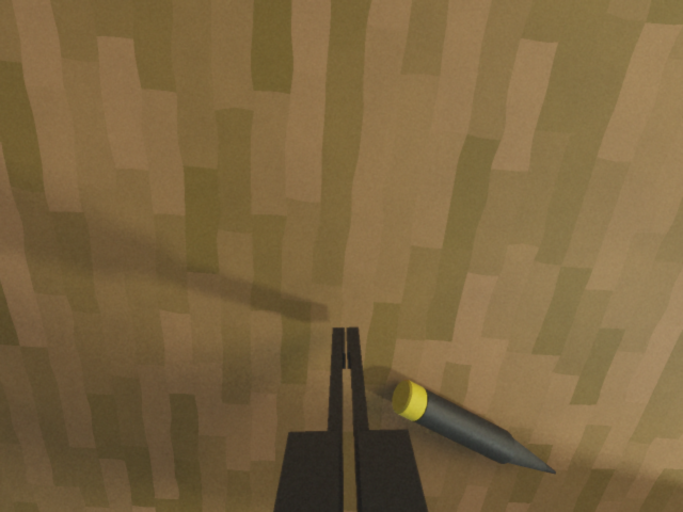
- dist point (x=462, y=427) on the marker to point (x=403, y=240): 10cm
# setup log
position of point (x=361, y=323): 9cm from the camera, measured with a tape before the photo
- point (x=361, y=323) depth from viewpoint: 9cm
